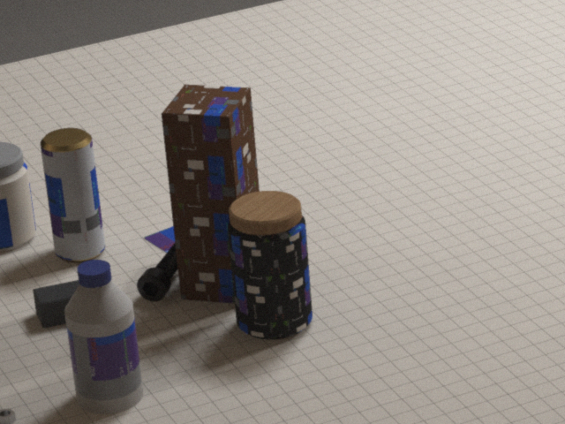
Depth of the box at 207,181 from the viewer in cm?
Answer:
212 centimeters
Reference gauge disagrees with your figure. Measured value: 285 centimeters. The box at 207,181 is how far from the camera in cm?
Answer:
285 centimeters
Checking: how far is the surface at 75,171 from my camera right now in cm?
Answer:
300 centimeters
